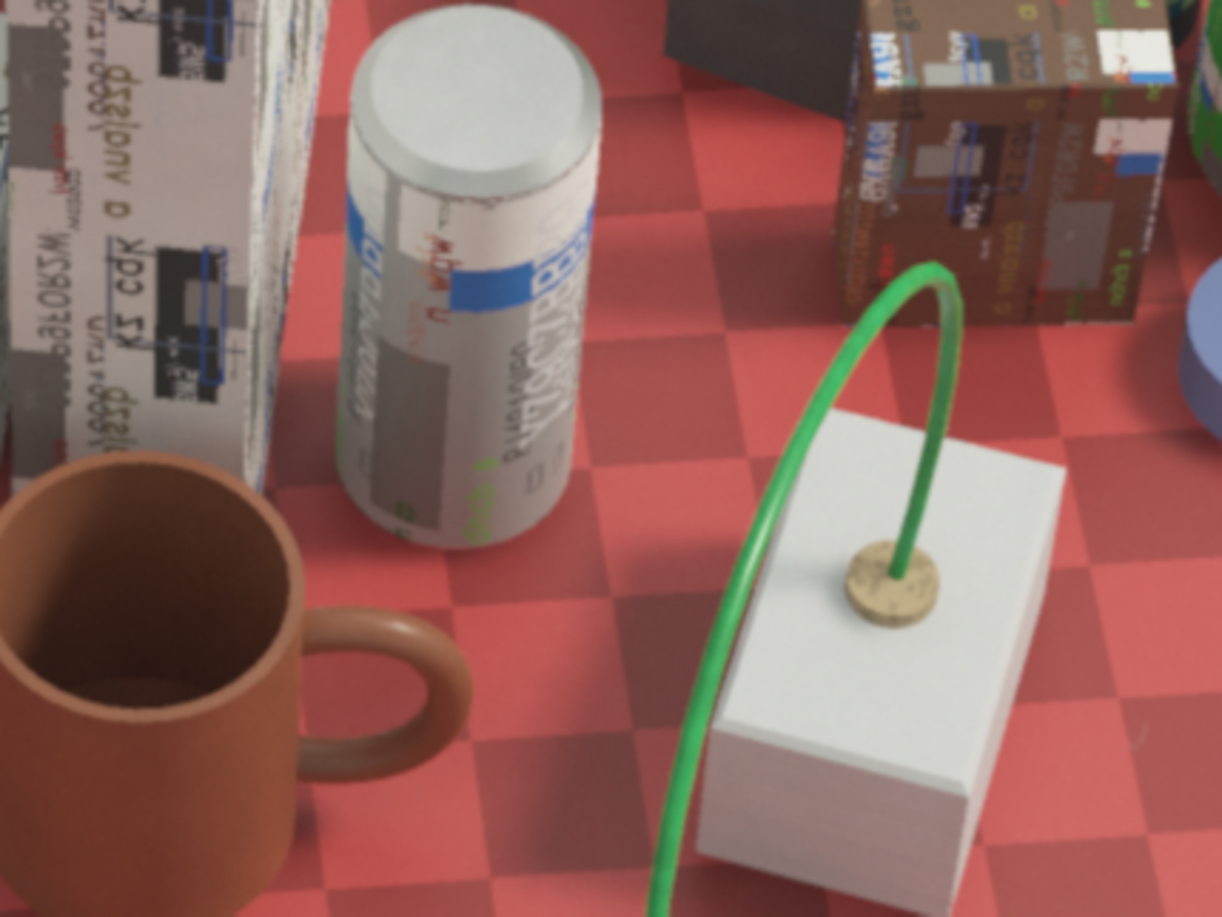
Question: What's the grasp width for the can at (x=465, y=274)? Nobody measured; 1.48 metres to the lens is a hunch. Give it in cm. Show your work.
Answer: Depth ~ 151.0 cm
Endpoints: (345, 271), (584, 283)
Size in the image = sqrt((584 - 345)**2 + (283 - 271)**2) = 239 px
Focal length ~ 7010 px
Actual size = depth * size in the image / focal length = 151.0 * 239 / 7010 = 5.1 cm
